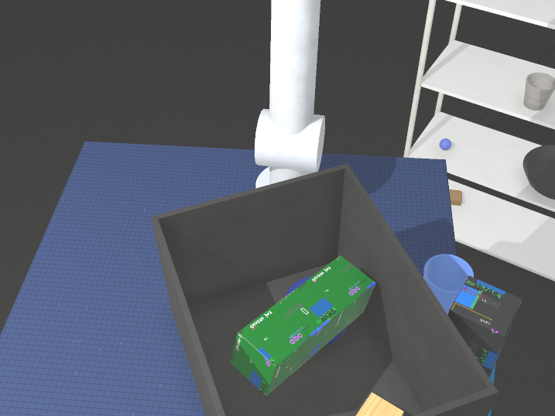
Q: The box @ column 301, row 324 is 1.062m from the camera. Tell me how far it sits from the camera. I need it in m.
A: 1.062
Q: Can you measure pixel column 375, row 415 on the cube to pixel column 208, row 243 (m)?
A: 0.4
